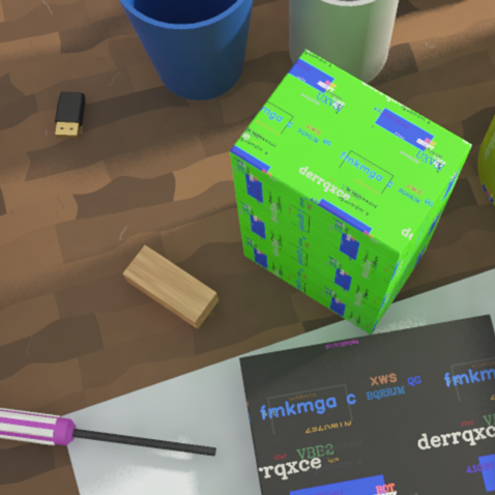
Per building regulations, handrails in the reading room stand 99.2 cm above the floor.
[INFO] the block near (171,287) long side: 5.7 cm
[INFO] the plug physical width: 1.8 cm
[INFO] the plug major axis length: 3.1 cm
